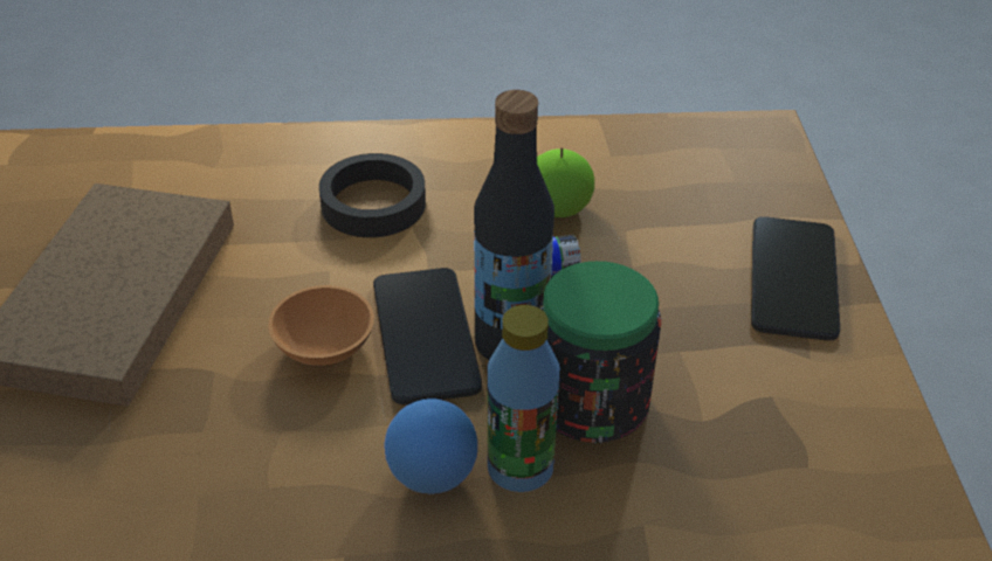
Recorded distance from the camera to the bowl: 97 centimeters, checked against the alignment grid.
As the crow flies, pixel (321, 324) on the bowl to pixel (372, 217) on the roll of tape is 12 centimeters.
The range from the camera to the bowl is 97 centimeters.
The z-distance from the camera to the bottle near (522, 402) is 78 centimeters.
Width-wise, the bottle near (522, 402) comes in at 5 centimeters.
